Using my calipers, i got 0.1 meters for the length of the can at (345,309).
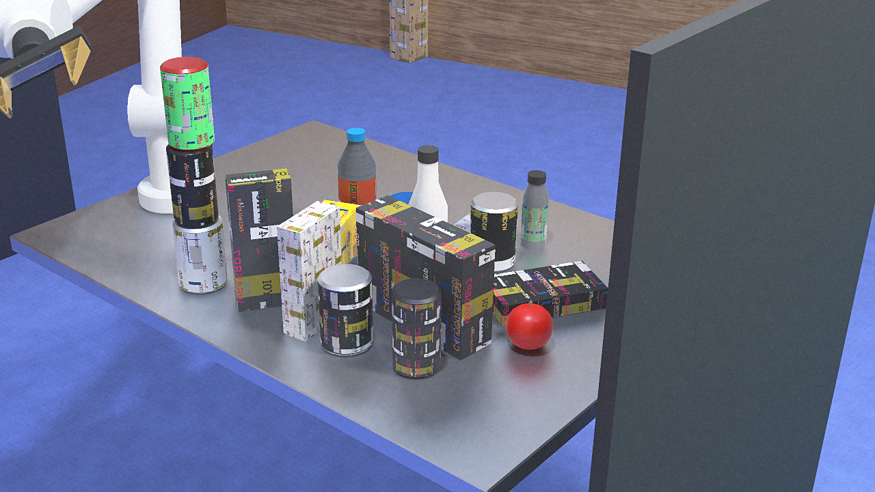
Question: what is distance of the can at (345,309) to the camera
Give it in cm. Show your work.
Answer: True size = 10.0 cm (as stated)
Edge pixels: (344, 264), (346, 355)
Apparent size = √((346 − 344)² + (355 − 264)²) = 91 px
Focal length ≈ 1090 px
Depth = focal length × true size / apparent size = 1090 × 10.0 / 91 = 119.8 cm
